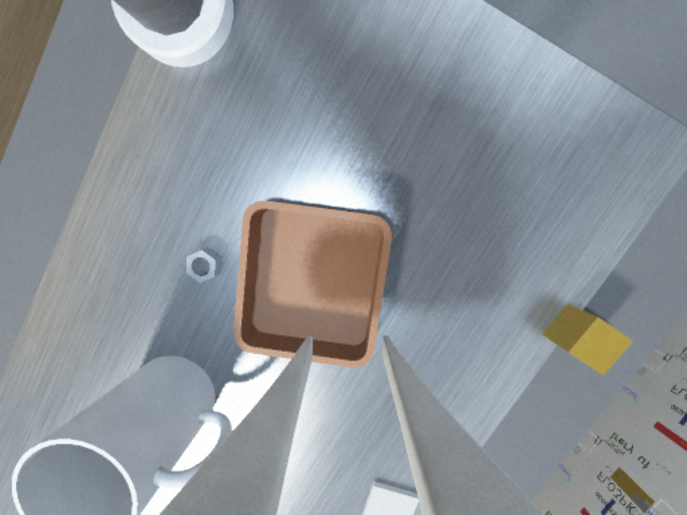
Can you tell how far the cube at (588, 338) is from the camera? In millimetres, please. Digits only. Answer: 249
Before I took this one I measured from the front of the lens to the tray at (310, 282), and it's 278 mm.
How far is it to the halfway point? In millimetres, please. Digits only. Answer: 139
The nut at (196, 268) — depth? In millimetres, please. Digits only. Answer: 277
